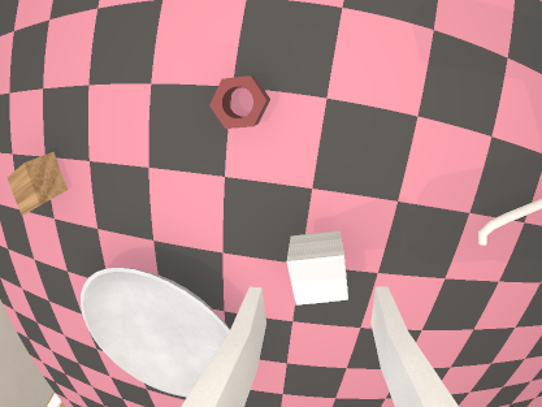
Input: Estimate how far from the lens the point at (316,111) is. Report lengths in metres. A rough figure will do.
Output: 0.15 m
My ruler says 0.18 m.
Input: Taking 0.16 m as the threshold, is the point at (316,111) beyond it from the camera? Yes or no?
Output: yes
